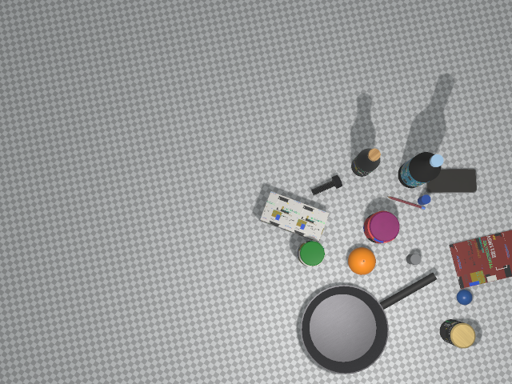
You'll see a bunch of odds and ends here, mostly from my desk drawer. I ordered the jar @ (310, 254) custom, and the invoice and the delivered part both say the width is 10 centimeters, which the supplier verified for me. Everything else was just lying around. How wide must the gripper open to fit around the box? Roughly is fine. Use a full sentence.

The true width of the box is 12 centimeters.

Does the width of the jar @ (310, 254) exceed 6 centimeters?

yes

